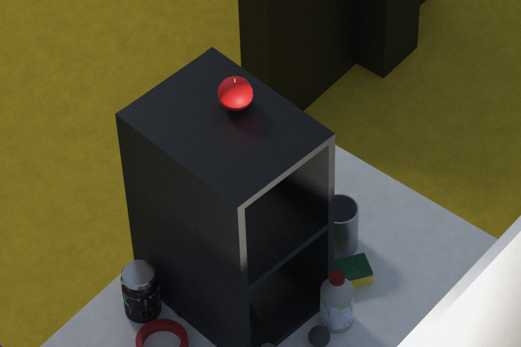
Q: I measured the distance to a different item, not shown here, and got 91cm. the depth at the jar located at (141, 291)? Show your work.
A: Actual span ≈ 7.1 cm
Edges: (122, 293), (159, 289)
Span in the image = √((159 - 122)² + (293 - 289)²) = 37 px
Focal length ≈ 1680 px
Distance from the camera = focal length · actual span / span in the image = 1680 · 7.1 / 37 = 322.4 cm
